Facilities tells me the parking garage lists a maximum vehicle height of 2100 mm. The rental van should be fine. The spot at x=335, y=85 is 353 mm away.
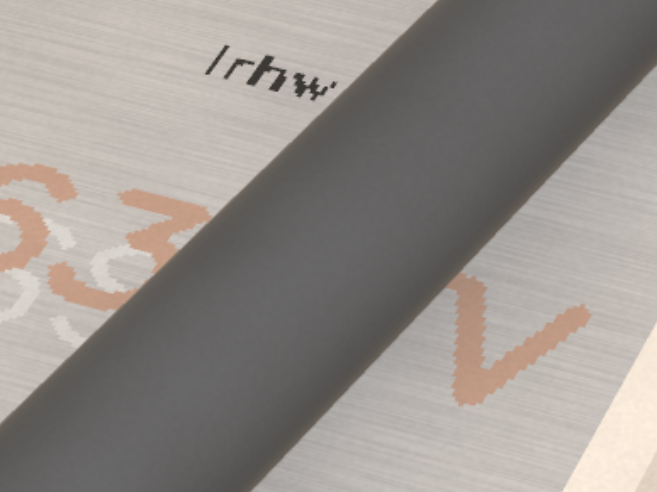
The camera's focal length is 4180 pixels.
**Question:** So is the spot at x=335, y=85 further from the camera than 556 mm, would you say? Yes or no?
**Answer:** no

